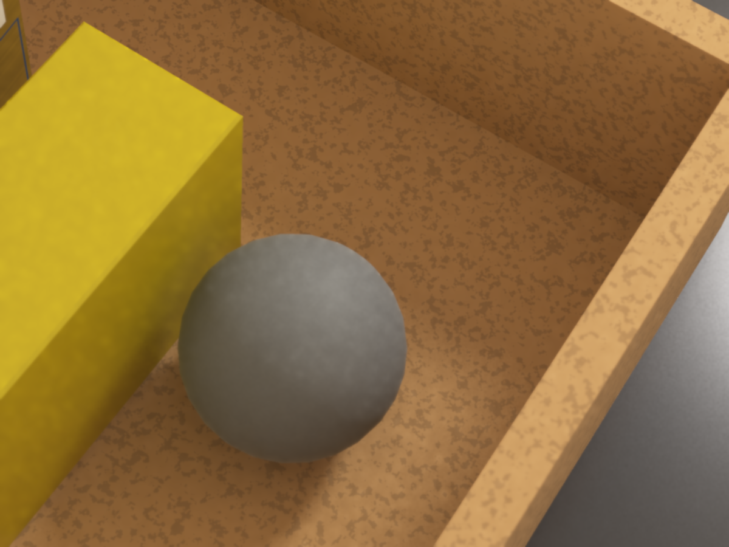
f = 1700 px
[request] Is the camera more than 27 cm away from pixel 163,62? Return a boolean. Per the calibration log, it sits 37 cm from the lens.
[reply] True
